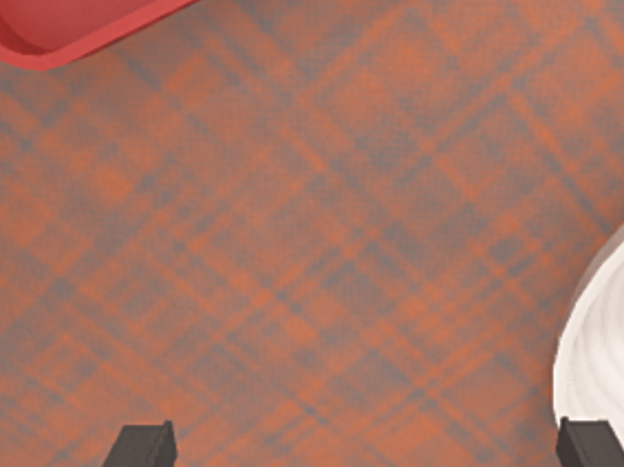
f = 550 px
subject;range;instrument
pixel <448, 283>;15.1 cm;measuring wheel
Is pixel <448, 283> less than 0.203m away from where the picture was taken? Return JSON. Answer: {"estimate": true}
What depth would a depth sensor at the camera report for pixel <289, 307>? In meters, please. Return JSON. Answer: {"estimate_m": 0.159}
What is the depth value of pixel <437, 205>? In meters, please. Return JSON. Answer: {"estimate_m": 0.141}
